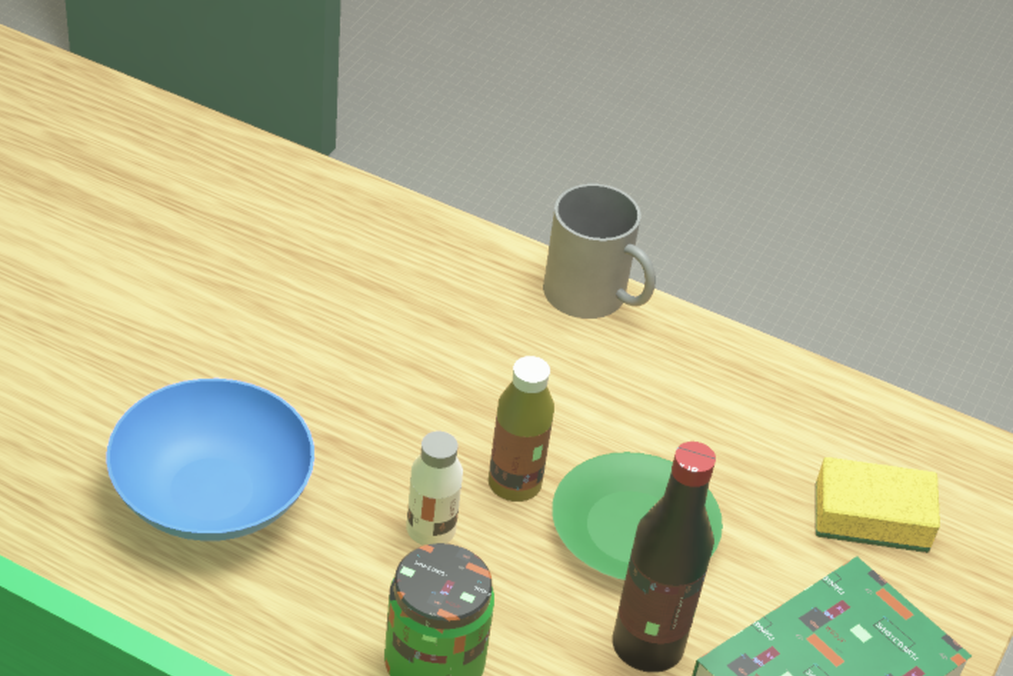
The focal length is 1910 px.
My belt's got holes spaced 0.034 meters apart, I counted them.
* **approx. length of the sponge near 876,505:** 0.1 meters.
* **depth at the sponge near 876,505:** 1.63 meters.
